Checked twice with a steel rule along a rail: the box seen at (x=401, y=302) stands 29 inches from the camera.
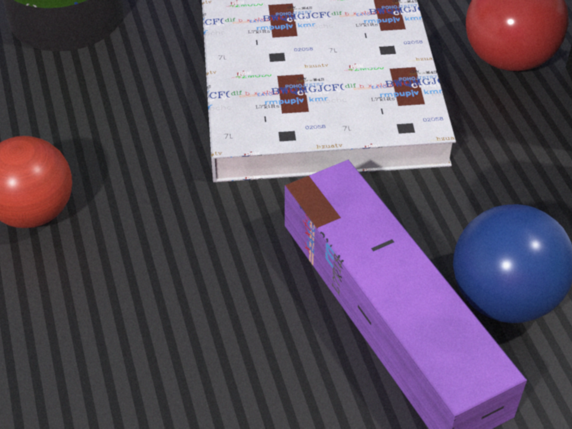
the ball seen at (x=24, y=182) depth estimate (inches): 31.3
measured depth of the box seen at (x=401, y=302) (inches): 29
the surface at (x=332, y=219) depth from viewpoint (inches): 31
